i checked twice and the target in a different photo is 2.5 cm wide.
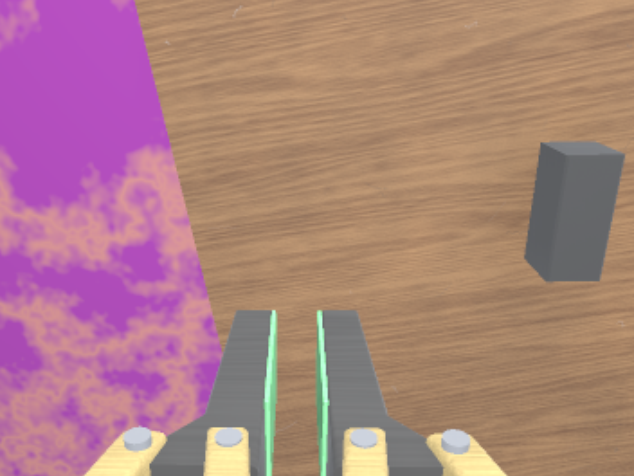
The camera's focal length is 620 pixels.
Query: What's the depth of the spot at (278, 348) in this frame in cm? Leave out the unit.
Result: 31.9
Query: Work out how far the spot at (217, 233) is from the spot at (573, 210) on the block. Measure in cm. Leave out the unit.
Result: 15.9
